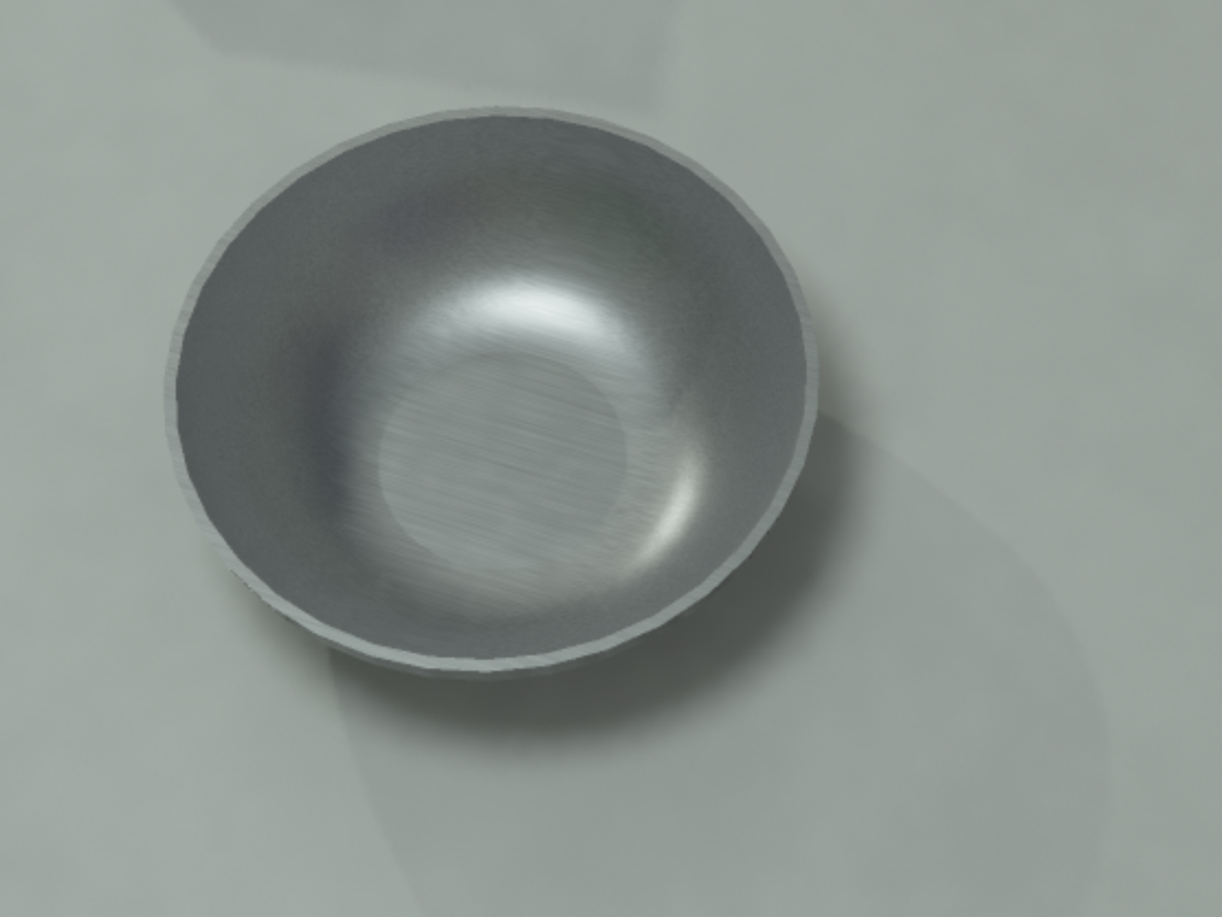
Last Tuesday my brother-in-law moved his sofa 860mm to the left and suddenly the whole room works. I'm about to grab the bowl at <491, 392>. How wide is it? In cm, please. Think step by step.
Depth: about 72.3 cm
Edges: (177, 472), (810, 314)
Size in pixels = sqrt((810 - 177)^2 + (472 - 314)^2) = 652 px
Focal length: about 2970 px
Real size = depth * size in pixels / focal length = 72.3 * 652 / 2970 = 15.9 cm
